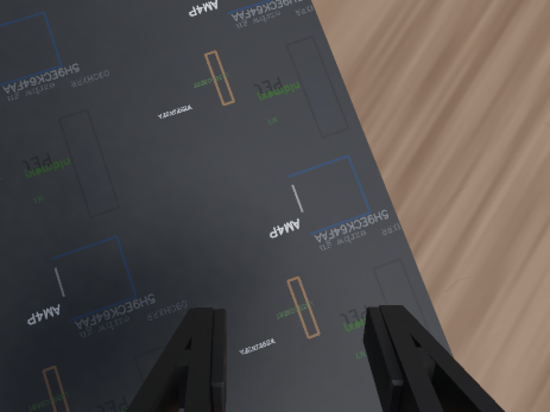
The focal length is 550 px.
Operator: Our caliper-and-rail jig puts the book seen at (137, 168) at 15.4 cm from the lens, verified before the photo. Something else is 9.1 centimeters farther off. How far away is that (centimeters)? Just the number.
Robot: 24.5
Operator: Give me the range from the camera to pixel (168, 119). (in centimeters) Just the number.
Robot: 15.7
